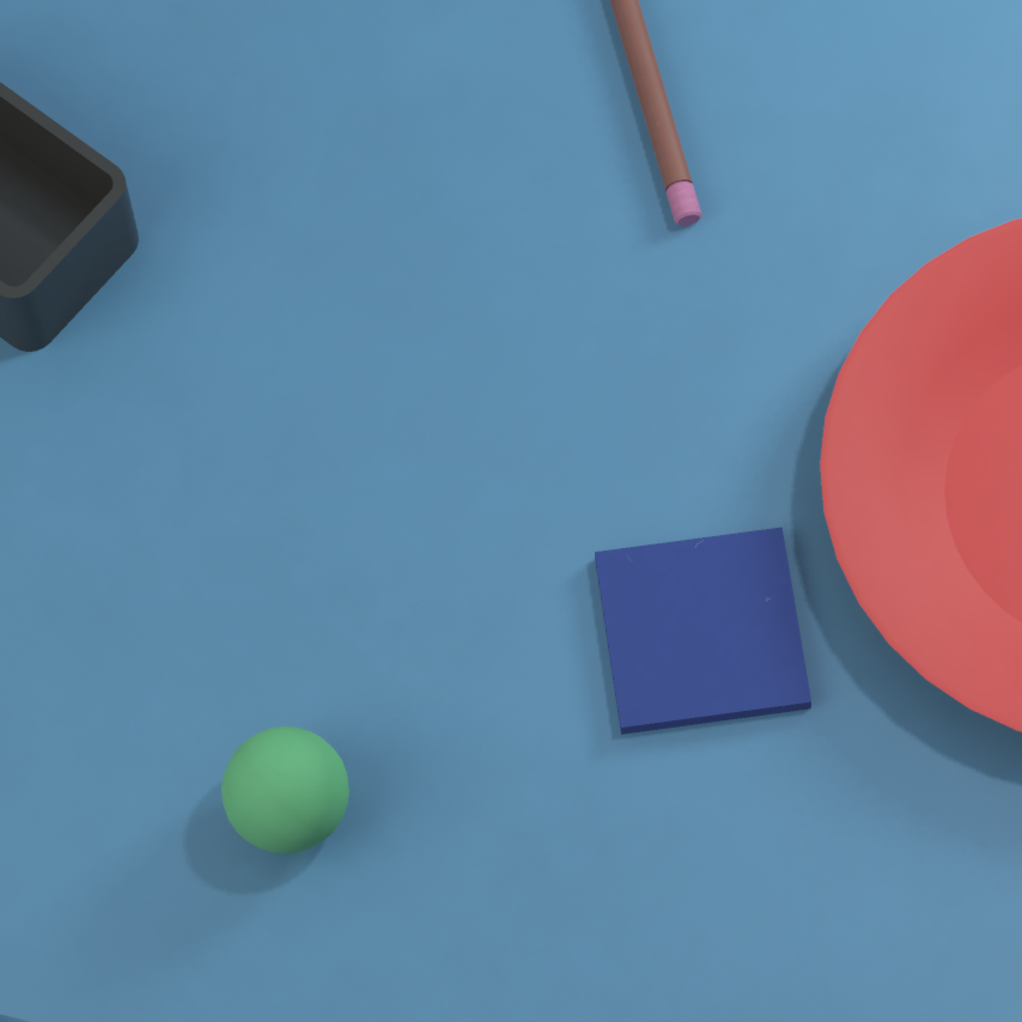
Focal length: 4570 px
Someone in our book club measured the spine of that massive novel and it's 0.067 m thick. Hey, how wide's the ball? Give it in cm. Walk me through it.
Distance ≈ 153.0 cm
Endpoints: (233, 755), (336, 824)
Apparent span = sqrt((336 - 233)^2 + (824 - 755)^2) = 124 px
True span = distance * apparent span / focal length = 153.0 * 124 / 4570 = 4.2 cm
